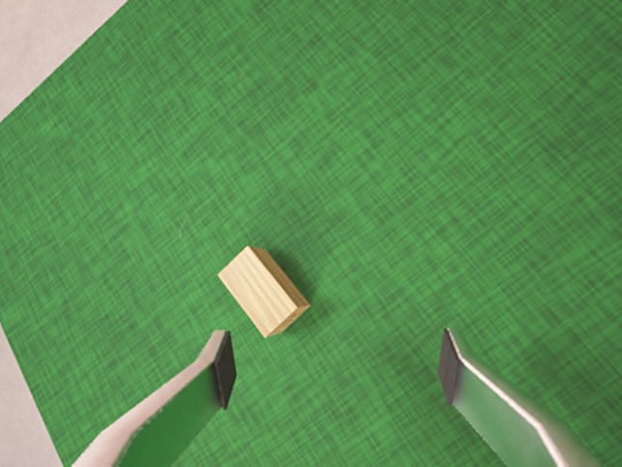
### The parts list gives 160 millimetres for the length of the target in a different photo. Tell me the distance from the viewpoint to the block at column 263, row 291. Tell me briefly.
Estimated at 214 millimetres.

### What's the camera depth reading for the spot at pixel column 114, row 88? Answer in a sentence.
The camera is 296 millimetres from the spot at pixel column 114, row 88.

